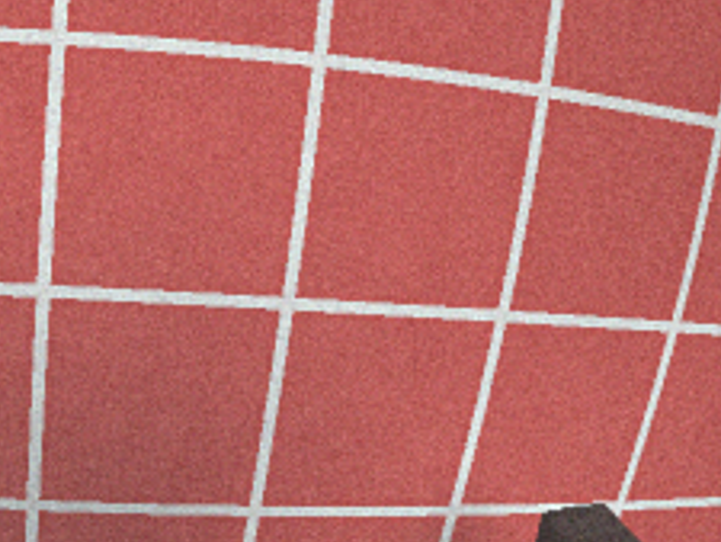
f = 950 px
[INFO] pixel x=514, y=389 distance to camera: 4.5 inches.
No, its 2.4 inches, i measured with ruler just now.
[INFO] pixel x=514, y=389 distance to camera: 2.4 inches.
